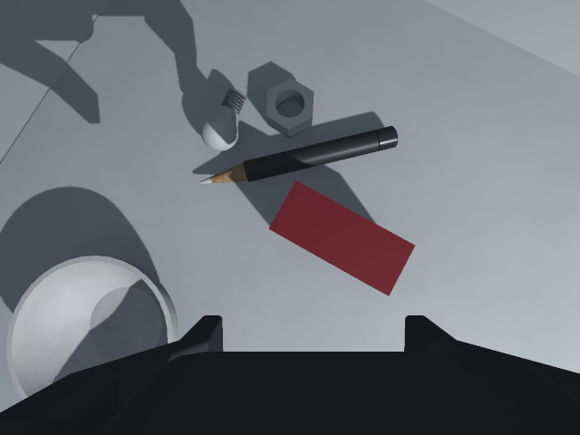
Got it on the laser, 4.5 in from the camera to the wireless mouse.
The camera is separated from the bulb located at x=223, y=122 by 7.9 in.
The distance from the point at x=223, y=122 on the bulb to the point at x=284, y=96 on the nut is 1.9 in.
